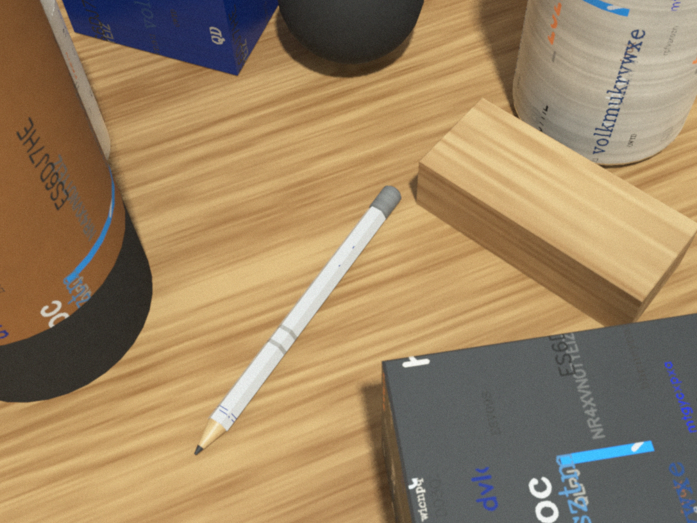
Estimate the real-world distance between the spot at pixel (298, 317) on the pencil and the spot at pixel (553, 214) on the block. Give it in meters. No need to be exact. ~0.09 m
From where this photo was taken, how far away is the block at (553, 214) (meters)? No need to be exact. ~0.3 m
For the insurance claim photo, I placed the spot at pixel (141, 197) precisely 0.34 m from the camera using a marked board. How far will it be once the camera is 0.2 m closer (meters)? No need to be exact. 0.14 m
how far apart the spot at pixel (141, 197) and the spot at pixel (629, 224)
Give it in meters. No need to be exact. ~0.17 m
